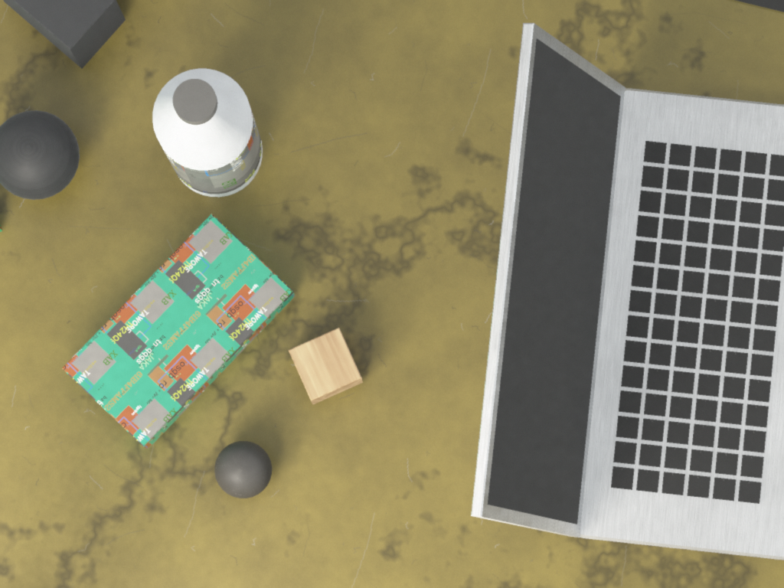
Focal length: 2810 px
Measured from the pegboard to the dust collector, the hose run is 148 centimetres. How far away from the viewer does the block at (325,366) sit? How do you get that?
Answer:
Actual span ~ 4.0 cm
Edge pixels: (301, 377), (350, 355)
Span in pixels = sqrt((350 - 301)**2 + (377 - 355)**2) = 54 px
Depth = focal length * actual span / span in pixels = 2810 * 4.0 / 54 = 208.1 cm
